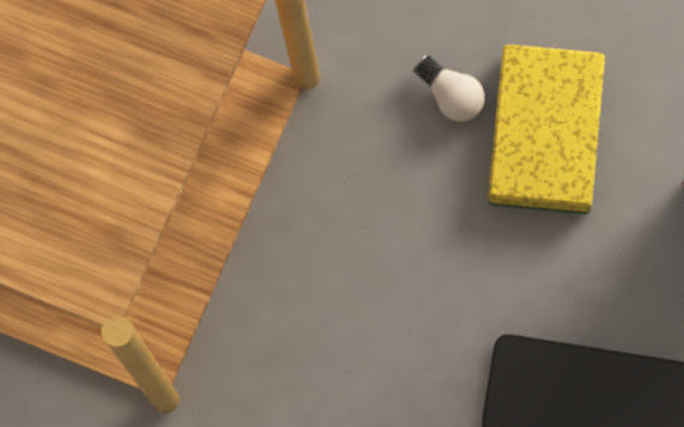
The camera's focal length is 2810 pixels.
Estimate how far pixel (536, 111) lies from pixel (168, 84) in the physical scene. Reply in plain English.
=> They're about 1.1 ft apart.
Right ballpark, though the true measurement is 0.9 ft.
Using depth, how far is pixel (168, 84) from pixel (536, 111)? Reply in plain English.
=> It comes to 0.9 ft.
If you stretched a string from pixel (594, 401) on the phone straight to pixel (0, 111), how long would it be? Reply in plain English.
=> I get 1.3 ft.
